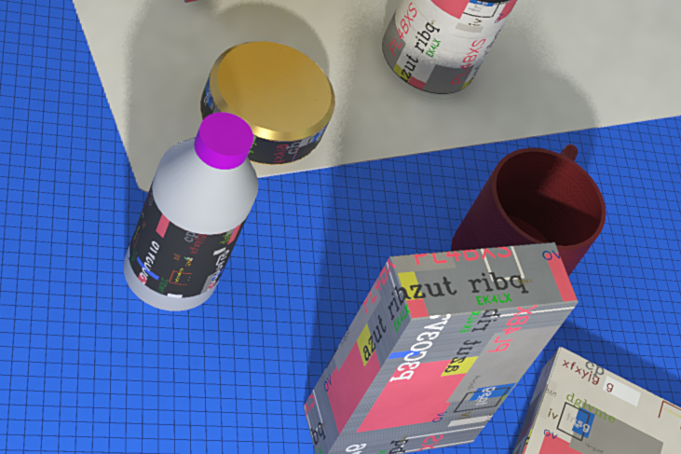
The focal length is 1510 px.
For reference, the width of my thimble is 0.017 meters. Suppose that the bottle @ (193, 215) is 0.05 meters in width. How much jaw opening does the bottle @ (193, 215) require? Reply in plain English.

0.05 meters wide.

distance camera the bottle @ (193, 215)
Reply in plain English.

The depth is 0.75 meters.

